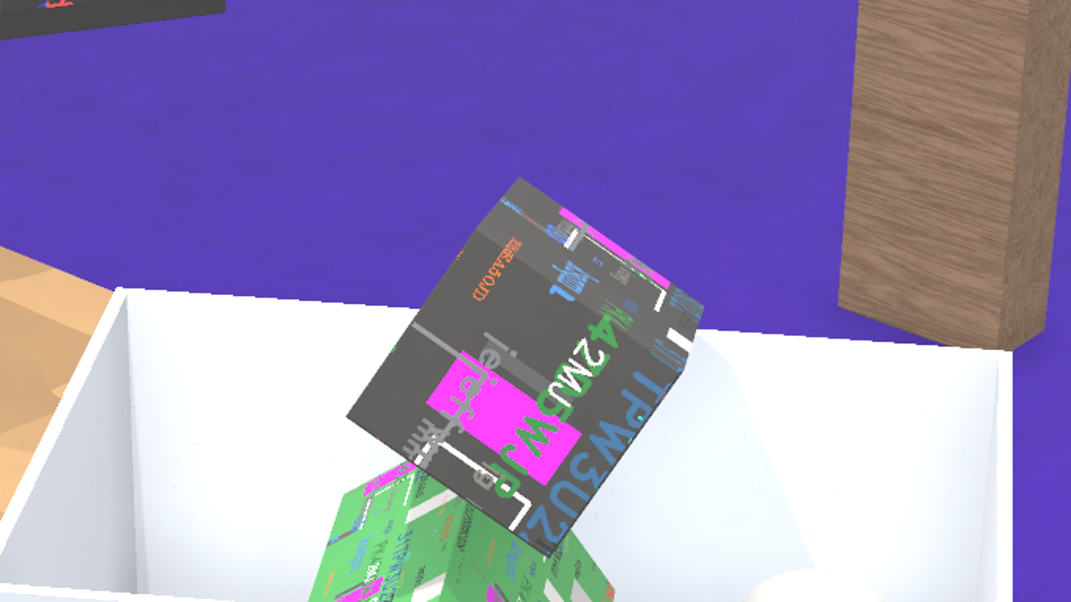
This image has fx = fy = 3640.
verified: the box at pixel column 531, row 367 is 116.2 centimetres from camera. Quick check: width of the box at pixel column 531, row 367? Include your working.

Depth ≈ 116.2 cm (from the question)
Edges: (430, 295), (633, 437)
Span in the image = √((633 − 430)² + (437 − 295)²) = 248 px
Real span = depth × span in the image / focal length = 116.2 × 248 / 3640 = 7.9 cm
